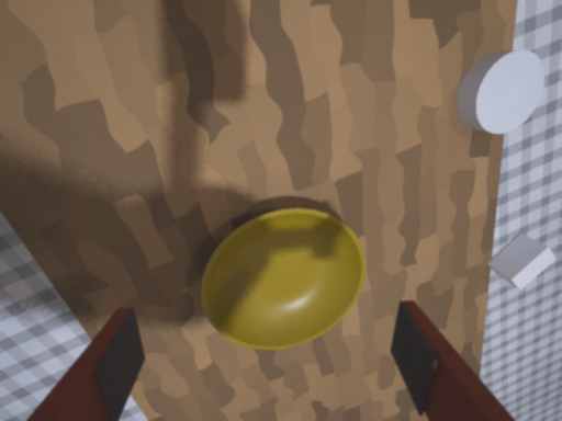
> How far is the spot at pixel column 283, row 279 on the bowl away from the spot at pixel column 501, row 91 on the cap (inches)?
Around 7.2 inches.
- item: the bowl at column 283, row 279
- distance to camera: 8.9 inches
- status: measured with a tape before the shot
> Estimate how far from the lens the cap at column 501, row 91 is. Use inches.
Around 7.6 inches.
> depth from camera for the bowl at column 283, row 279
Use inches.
8.9 inches.
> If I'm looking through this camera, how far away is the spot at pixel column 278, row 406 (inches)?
Around 11.3 inches.
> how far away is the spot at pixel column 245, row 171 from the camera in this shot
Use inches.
Around 7.6 inches.
